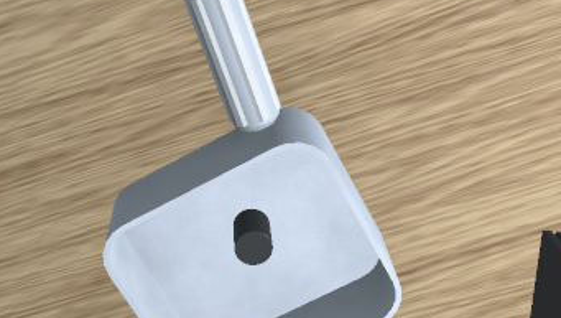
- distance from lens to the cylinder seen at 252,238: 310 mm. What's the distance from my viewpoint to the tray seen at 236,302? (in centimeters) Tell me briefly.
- 34.1 cm from the camera.
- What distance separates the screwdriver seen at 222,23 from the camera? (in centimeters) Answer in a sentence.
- That's 28.3 cm.
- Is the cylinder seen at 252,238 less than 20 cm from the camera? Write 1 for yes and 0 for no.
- 0
